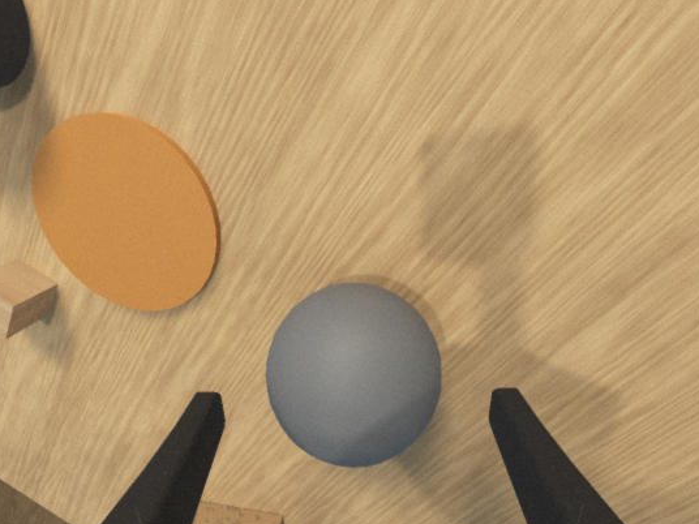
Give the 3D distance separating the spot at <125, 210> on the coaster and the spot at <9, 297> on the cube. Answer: The straight-line distance between the spot at <125, 210> on the coaster and the spot at <9, 297> on the cube is 2.9 inches.
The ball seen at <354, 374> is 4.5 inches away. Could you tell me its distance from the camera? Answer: The depth of the ball seen at <354, 374> is 4.5 inches.
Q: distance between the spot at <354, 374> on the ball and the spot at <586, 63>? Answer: The direct distance between the spot at <354, 374> on the ball and the spot at <586, 63> works out to 4.6 inches.
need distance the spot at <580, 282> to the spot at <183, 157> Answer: The distance from the spot at <580, 282> to the spot at <183, 157> is 6.3 inches.
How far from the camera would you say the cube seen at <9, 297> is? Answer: Measured from the camera, the cube seen at <9, 297> is 7.2 inches away.
